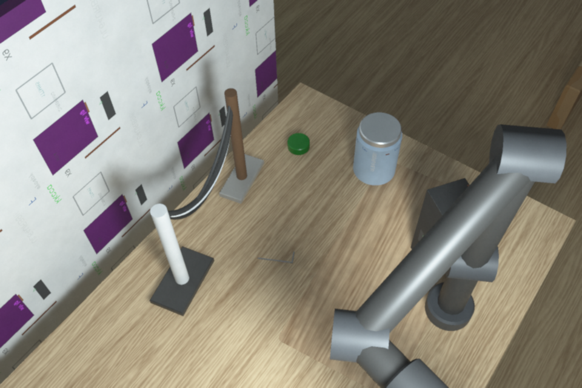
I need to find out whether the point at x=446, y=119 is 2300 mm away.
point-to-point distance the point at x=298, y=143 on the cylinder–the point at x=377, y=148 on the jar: 209 mm
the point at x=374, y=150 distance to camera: 1195 mm
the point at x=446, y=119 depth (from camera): 2257 mm
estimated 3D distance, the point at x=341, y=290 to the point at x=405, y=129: 1202 mm
